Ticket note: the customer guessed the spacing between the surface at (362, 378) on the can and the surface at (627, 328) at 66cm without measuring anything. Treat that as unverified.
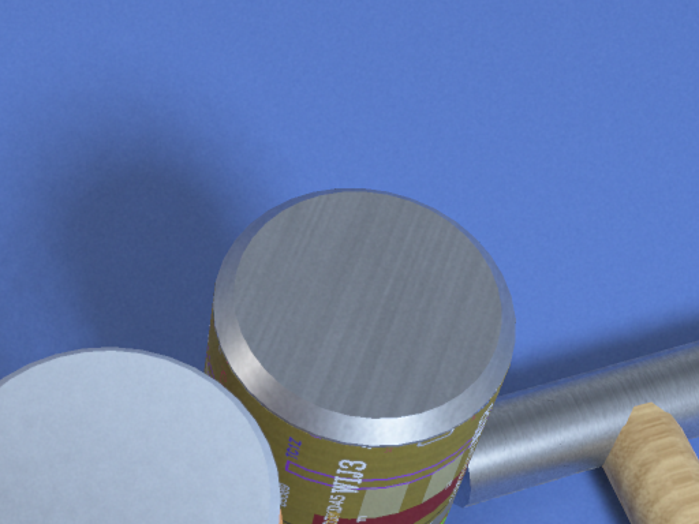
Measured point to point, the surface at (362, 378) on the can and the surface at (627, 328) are 18.6cm apart.
